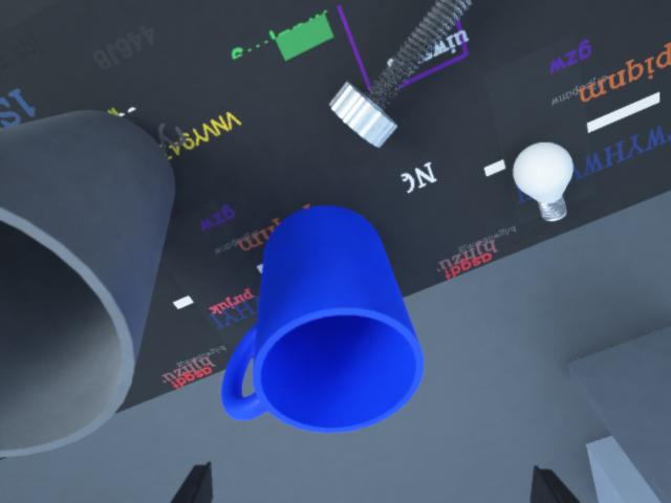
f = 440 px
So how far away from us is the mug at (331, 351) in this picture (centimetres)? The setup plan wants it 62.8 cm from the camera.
22.4 cm.
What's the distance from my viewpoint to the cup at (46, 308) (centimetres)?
17.6 cm.
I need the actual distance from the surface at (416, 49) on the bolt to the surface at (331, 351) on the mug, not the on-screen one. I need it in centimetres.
14.4 cm.
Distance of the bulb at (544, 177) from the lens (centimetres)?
20.2 cm.
